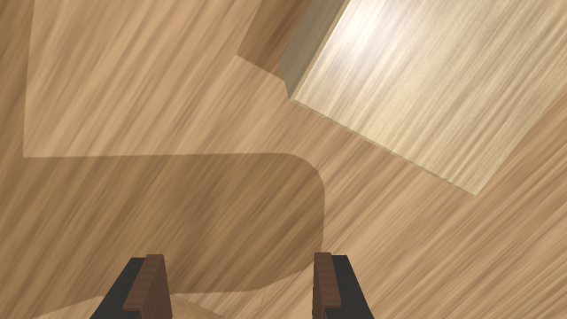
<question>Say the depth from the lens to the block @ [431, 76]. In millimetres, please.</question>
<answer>99</answer>
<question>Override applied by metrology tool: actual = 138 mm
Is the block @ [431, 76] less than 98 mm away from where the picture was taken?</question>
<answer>nope</answer>
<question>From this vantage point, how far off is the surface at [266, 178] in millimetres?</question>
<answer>245</answer>
